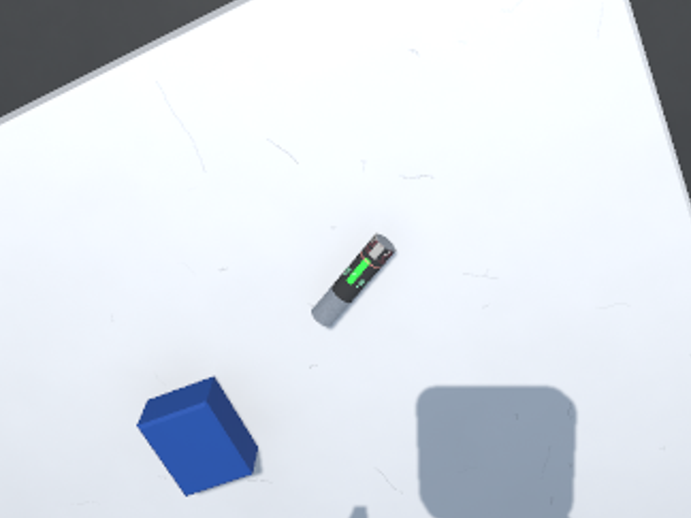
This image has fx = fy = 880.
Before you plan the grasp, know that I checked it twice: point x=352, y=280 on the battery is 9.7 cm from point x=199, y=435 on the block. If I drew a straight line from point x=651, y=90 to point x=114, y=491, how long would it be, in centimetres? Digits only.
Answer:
30
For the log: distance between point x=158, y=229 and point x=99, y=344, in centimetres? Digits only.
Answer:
6.4
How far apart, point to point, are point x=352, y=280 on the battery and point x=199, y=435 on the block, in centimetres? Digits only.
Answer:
9.7
